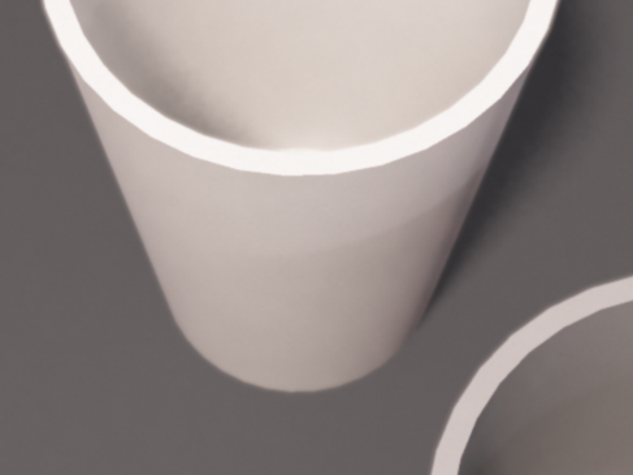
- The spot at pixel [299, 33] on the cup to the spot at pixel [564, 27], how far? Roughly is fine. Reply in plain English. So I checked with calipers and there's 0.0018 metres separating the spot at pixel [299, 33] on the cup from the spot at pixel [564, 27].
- 0.0018 metres can't be right. It looks like about 0.07 metres.
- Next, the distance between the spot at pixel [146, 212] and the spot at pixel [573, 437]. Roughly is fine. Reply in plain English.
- Close to 0.07 metres.
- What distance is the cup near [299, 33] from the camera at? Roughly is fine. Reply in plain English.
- Looks like 0.32 metres.
